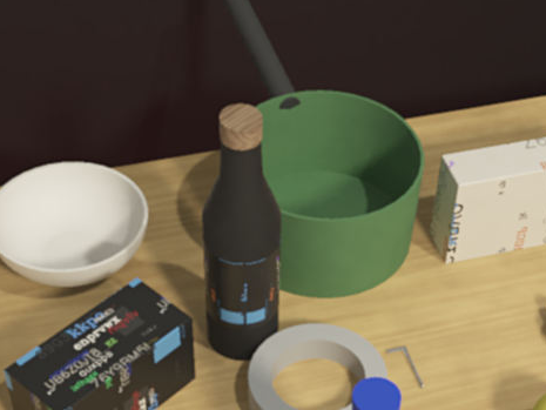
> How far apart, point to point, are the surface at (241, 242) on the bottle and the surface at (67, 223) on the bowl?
25.8 centimeters
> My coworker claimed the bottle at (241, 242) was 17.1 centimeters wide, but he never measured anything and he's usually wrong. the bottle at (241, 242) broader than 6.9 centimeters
No
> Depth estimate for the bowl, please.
109.4 centimeters
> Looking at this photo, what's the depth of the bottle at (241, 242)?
90.8 centimeters
